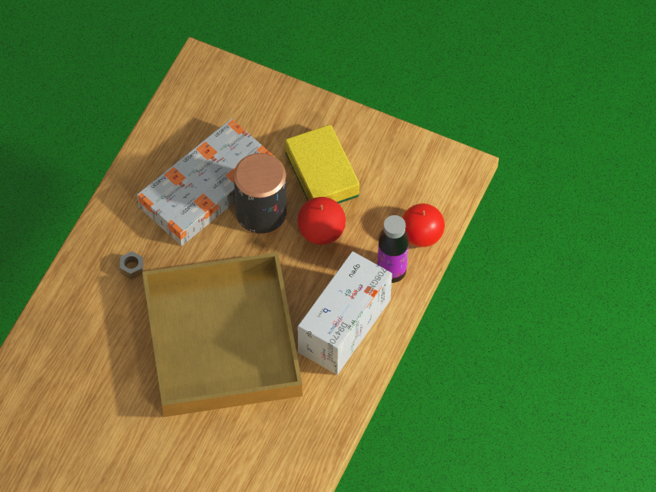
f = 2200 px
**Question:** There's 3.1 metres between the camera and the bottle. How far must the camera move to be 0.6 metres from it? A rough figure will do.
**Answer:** 2.5 metres

